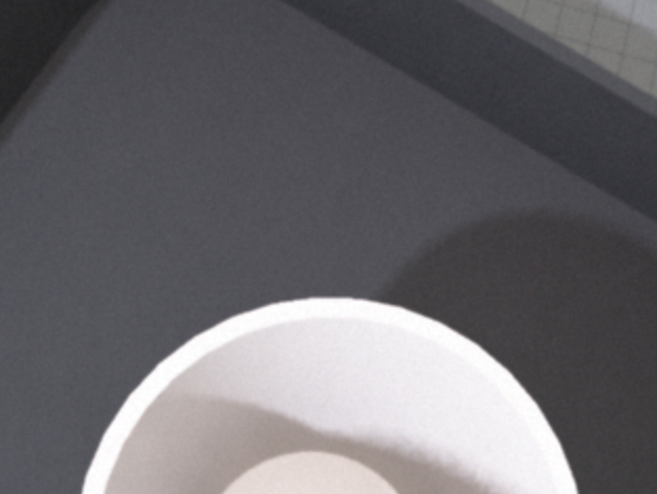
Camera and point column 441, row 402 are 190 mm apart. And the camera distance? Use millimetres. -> That's given as 190 mm.
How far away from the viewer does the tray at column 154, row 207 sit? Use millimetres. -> That's 254 mm.
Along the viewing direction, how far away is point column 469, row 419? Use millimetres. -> Depth: 187 mm.
